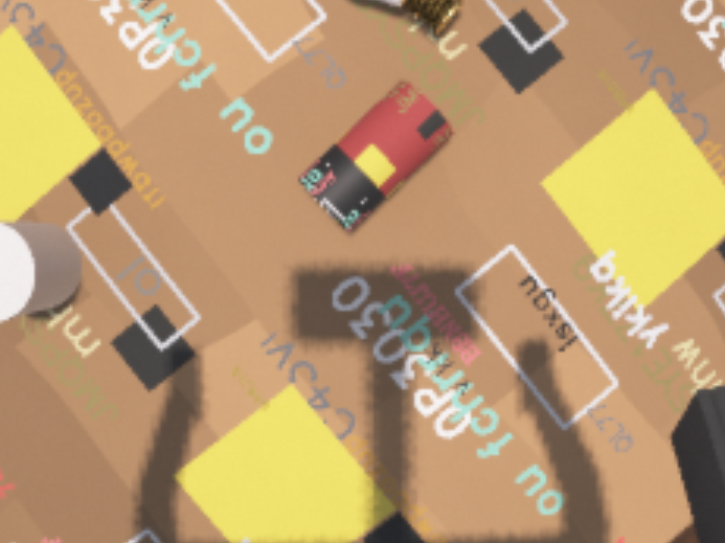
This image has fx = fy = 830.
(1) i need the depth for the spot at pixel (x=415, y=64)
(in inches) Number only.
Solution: 11.6
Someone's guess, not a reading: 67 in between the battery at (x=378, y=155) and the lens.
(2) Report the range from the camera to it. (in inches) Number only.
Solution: 10.7
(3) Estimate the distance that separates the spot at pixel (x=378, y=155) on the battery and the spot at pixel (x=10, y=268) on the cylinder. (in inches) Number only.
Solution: 4.9
